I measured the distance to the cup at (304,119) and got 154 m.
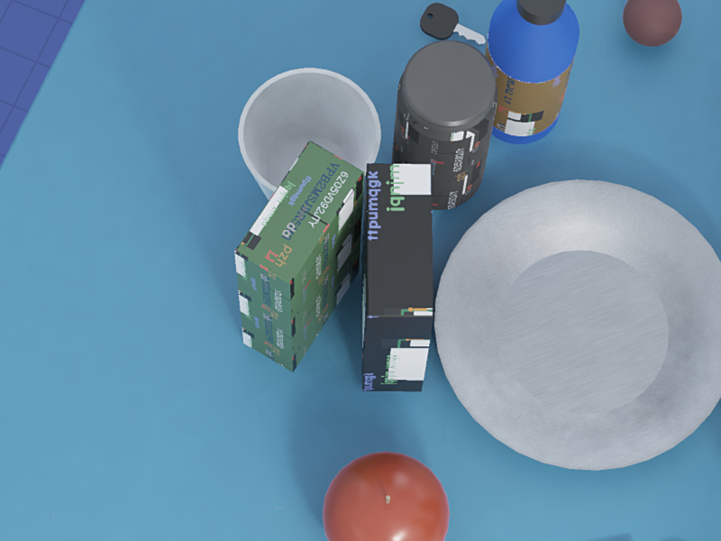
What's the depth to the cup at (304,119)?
I think there's been a mix-up: it looks like 154 cm, not 154 m.
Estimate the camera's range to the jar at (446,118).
Close to 141 cm.
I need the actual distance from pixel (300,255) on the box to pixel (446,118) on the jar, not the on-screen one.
About 14 cm apart.
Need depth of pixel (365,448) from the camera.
150 cm.
